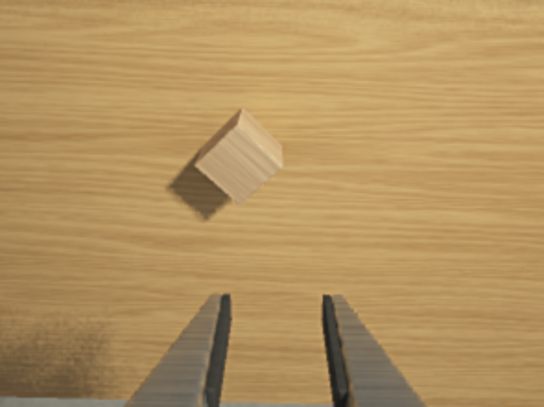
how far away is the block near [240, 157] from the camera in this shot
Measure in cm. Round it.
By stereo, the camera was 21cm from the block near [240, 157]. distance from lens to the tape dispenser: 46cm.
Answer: 21
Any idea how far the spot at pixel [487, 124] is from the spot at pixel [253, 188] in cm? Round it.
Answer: 15
